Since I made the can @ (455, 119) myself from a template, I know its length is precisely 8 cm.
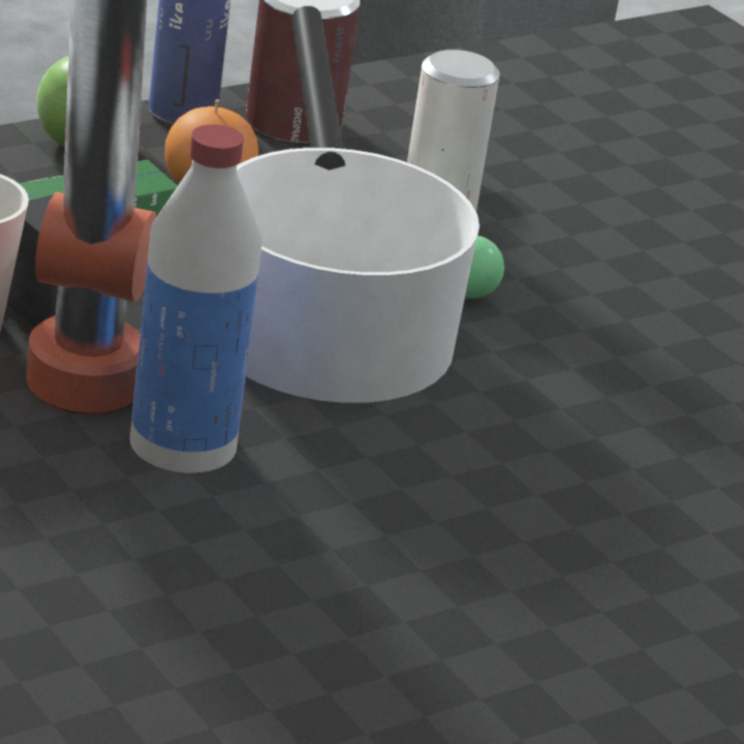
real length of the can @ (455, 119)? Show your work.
Physical size = 8.0 cm (your figure)
No estimate is needed, so the answer is 8.0 cm.
